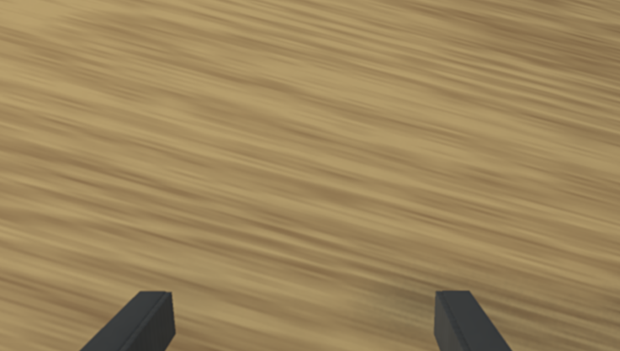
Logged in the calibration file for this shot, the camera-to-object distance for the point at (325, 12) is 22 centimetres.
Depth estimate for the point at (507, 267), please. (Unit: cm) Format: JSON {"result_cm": 17.2}
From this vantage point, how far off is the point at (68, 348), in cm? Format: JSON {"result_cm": 15.7}
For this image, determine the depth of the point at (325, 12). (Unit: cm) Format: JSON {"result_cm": 22}
